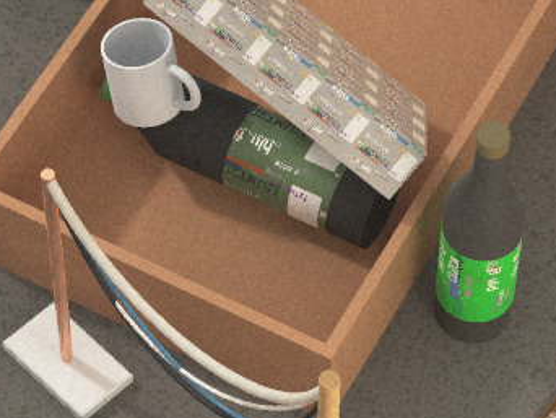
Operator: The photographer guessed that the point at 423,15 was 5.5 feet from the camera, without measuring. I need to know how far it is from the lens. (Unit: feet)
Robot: 9.9
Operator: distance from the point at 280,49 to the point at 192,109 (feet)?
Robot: 0.5
